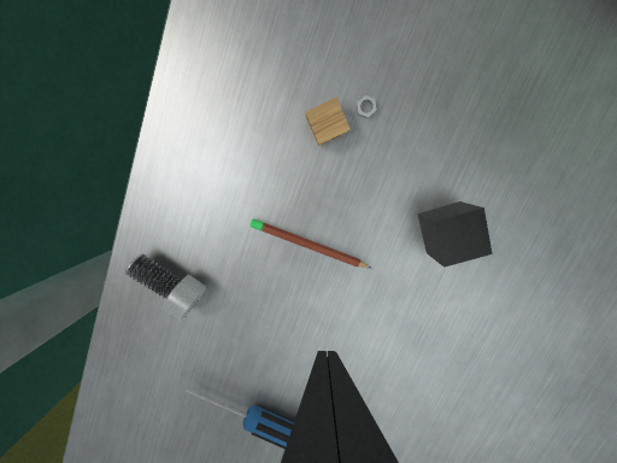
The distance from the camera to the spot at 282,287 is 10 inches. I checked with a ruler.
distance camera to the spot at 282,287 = 10 inches
